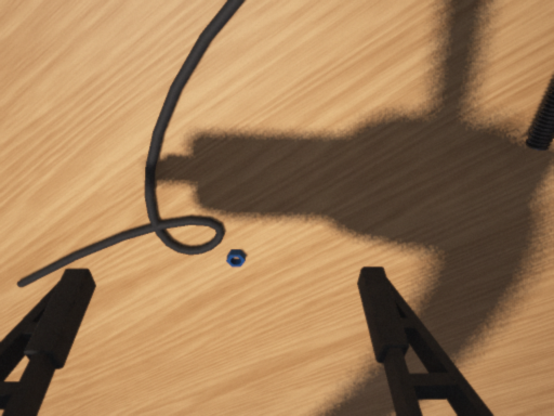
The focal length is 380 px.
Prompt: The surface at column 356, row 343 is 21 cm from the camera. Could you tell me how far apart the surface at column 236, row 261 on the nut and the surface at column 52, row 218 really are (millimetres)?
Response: 76

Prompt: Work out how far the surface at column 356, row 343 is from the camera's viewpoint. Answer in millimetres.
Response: 210

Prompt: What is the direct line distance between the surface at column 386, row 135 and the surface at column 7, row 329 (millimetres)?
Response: 207

